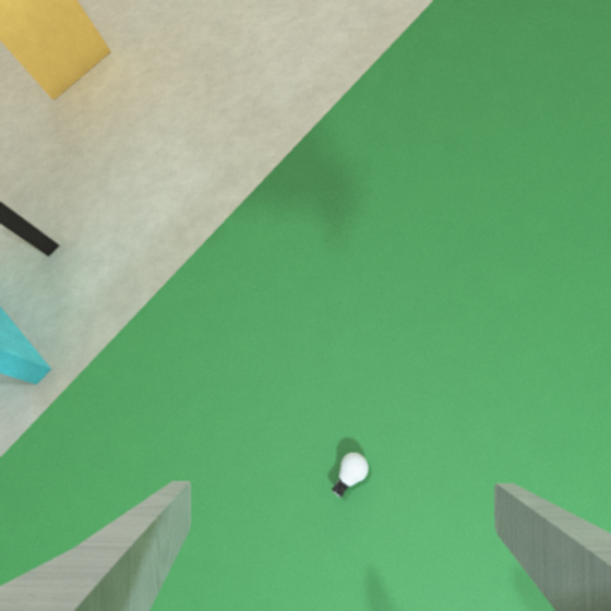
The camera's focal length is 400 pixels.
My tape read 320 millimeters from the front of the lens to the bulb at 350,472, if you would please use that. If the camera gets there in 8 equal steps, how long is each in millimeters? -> 40
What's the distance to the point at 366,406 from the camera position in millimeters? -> 361
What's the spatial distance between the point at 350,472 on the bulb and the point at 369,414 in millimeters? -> 57
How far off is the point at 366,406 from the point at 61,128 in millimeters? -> 2439
